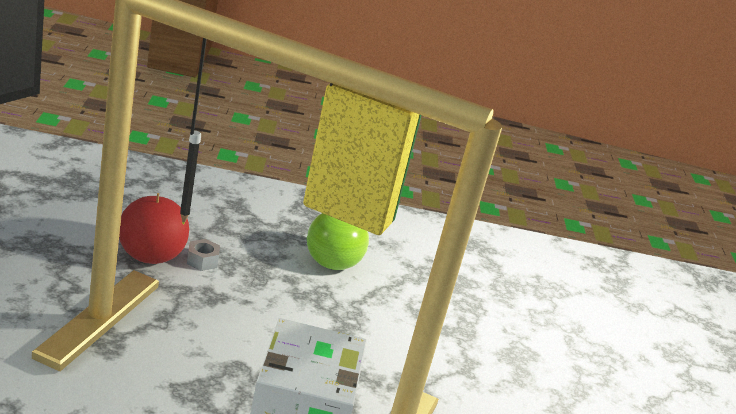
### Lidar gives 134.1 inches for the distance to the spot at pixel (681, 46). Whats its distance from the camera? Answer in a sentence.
The stated value is 134.1 inches.

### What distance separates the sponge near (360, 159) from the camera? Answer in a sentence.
That's 31.2 inches.

